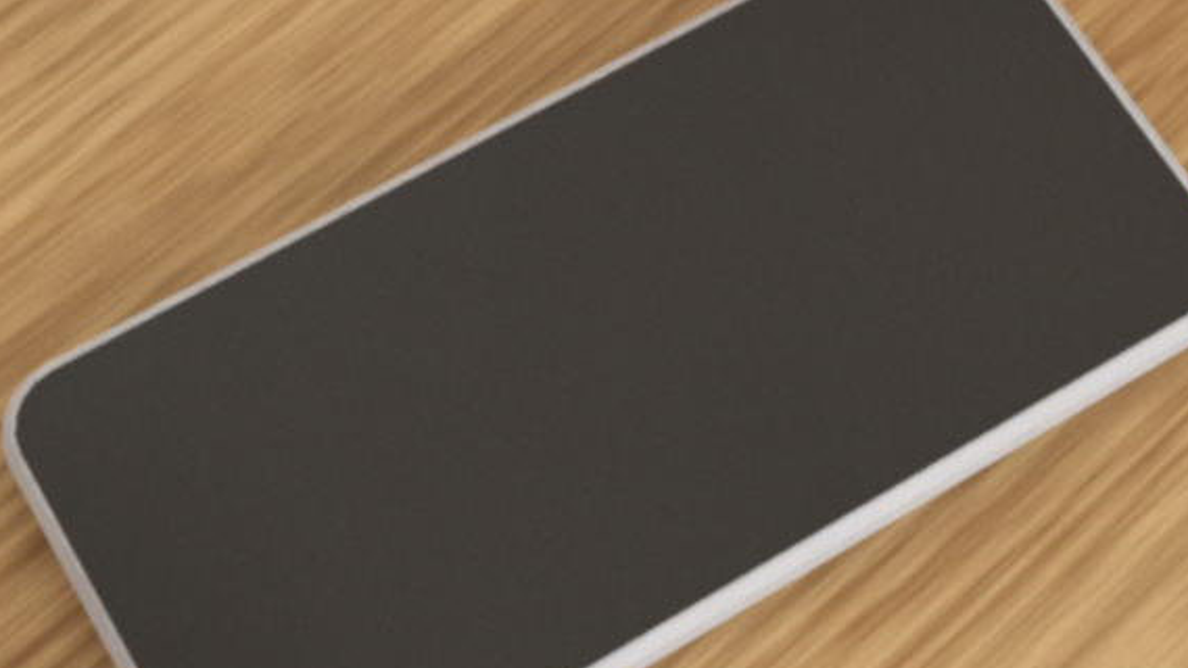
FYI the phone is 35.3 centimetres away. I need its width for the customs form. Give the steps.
Distance ≈ 35.3 cm (your figure)
Edges: (481, 133), (758, 600)
Size in pixels = √((758 - 481)² + (600 - 133)²) = 543 px
Focal length ≈ 2810 px
True size = distance · size in pixels / focal length = 35.3 · 543 / 2810 = 6.8 cm
